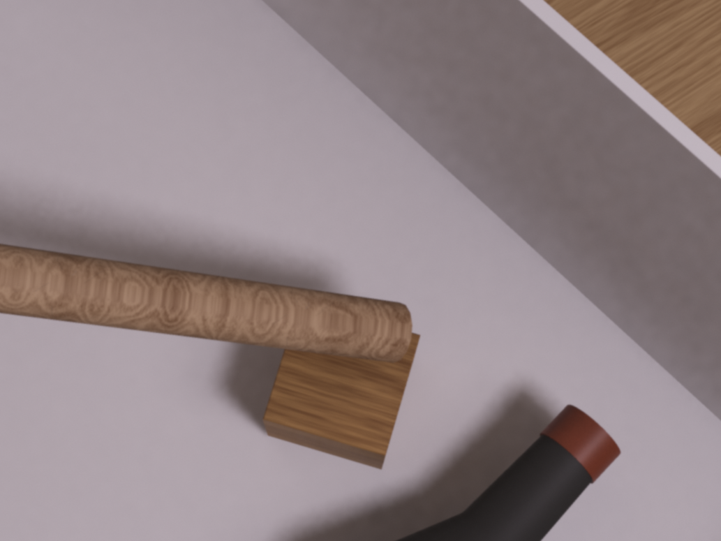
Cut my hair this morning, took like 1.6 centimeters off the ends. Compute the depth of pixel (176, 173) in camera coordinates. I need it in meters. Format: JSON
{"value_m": 0.732}
